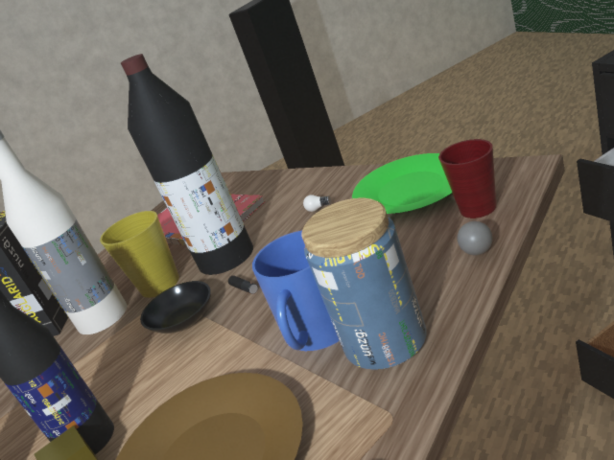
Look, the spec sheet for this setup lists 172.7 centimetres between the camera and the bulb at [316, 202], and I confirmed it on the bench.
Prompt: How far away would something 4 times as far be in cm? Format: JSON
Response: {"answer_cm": 690.8}

